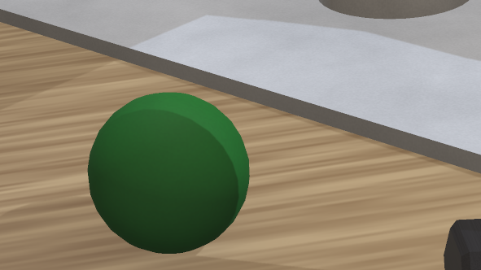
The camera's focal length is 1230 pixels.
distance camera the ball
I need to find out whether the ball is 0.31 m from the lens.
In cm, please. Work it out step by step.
True size ≈ 4.1 cm
Edge pixels: (107, 121), (229, 224)
Size in the image = sqrt((229 - 107)^2 + (224 - 121)^2) = 160 px
Distance from the camera = focal length * true size / size in the image = 1230 * 4.1 / 160 = 31.5 cm
